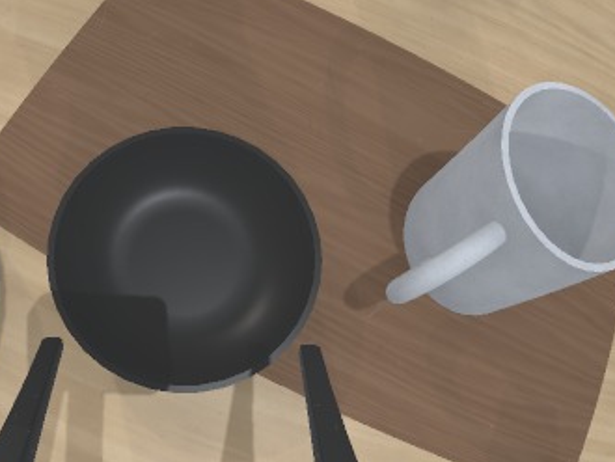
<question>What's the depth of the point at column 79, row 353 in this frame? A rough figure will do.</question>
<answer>22 centimeters</answer>
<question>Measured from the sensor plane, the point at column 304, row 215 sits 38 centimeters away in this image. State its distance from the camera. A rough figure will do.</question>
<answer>38 centimeters</answer>
